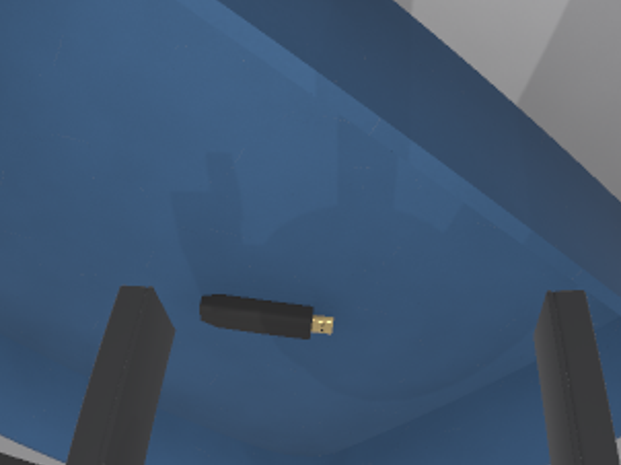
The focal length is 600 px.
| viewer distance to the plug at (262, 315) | 0.196 m |
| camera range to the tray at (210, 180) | 0.164 m |
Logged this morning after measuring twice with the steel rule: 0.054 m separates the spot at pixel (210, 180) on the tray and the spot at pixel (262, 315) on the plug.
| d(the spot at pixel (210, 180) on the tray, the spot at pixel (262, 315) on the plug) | 0.054 m |
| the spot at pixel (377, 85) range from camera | 0.096 m |
